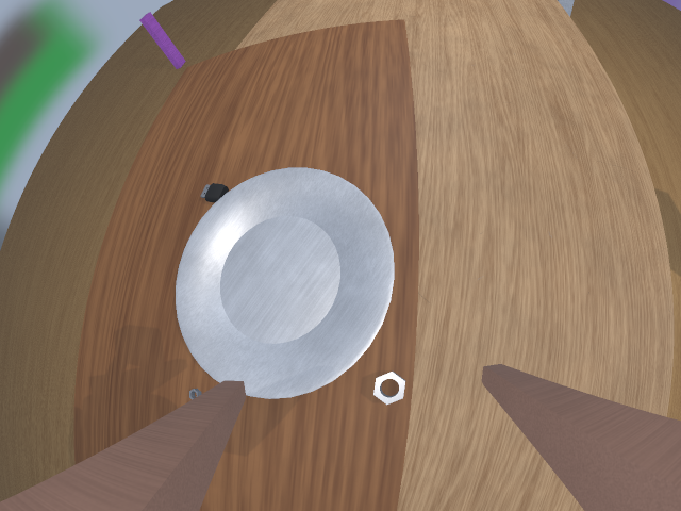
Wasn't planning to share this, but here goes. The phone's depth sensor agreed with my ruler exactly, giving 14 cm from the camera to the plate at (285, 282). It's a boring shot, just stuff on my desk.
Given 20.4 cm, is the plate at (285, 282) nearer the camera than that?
yes
